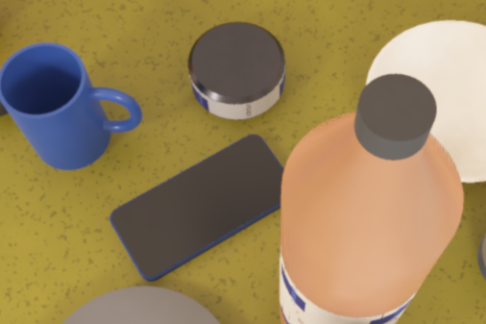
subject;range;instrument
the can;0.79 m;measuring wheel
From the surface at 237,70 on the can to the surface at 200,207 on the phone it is 0.16 m.
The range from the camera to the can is 0.79 m.
